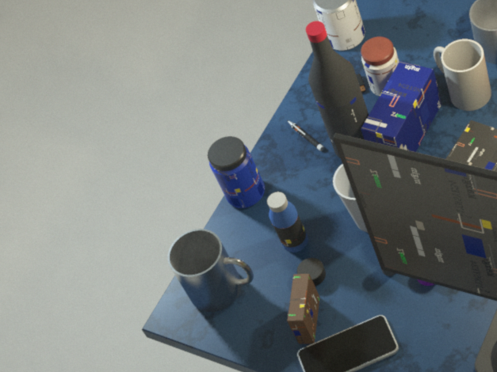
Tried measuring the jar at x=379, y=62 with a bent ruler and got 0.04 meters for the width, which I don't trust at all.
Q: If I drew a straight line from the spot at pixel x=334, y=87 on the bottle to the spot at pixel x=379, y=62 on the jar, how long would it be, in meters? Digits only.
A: 0.17
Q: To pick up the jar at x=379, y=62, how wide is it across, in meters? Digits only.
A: 0.06
